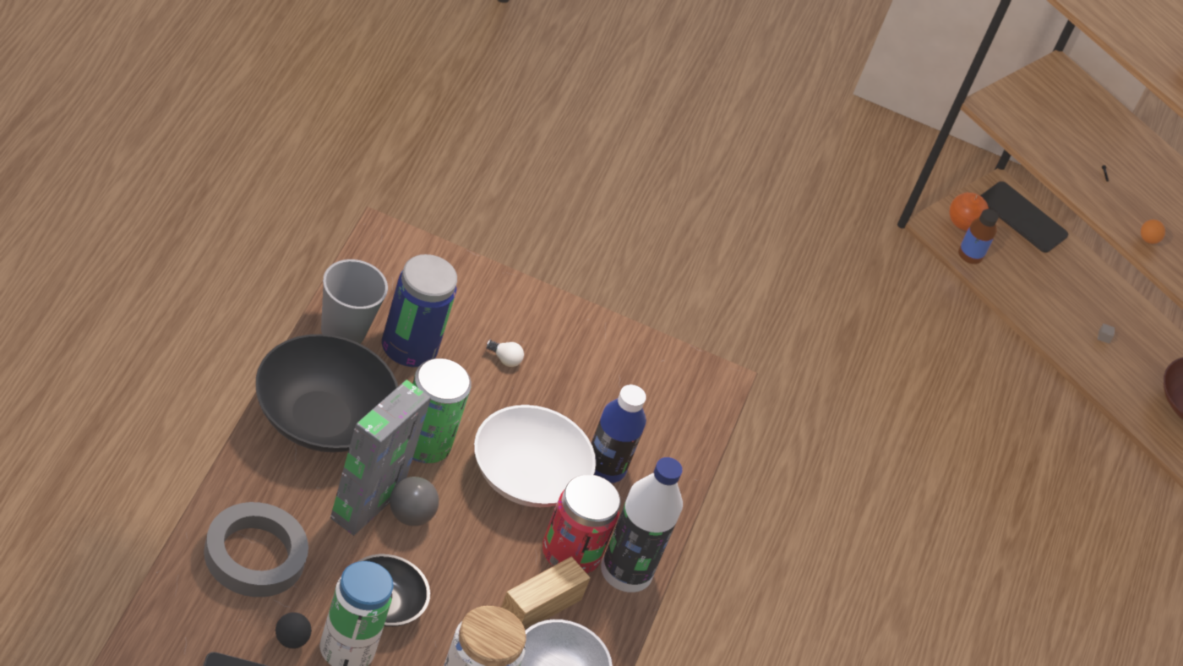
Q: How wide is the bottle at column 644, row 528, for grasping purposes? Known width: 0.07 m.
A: 0.07 m
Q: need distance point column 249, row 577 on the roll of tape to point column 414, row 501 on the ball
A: around 0.24 m
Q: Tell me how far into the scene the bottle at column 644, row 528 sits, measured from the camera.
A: around 3.66 m
